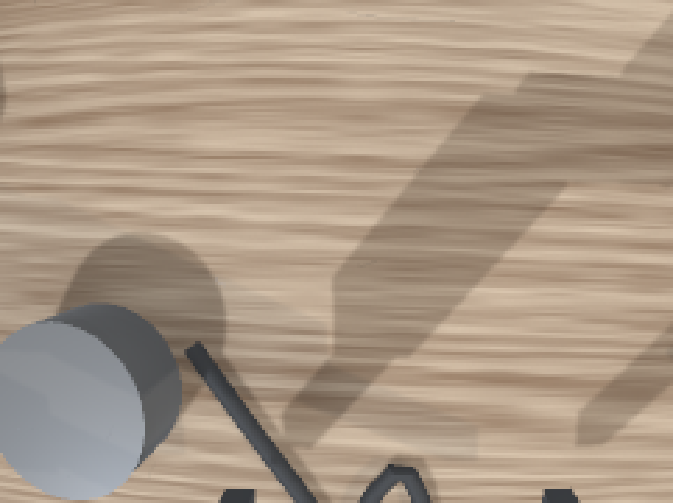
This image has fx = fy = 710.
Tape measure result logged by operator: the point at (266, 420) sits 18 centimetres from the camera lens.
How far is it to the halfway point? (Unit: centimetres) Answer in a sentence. That would be 9 centimetres.
